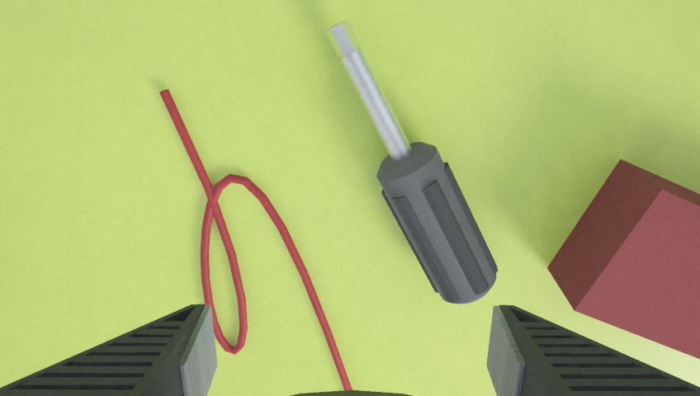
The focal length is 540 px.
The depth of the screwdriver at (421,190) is 19 centimetres.
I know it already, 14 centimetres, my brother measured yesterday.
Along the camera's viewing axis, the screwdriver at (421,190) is 14 centimetres out.
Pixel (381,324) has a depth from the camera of 18 centimetres.
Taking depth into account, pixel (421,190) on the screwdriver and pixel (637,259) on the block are 6 centimetres apart.
